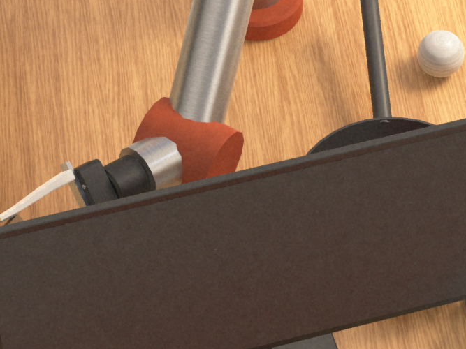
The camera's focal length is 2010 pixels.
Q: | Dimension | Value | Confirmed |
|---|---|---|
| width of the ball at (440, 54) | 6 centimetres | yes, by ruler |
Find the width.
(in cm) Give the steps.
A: Physical span ≈ 6.0 cm, as given
No estimate is needed, so the answer is 6.0 cm.
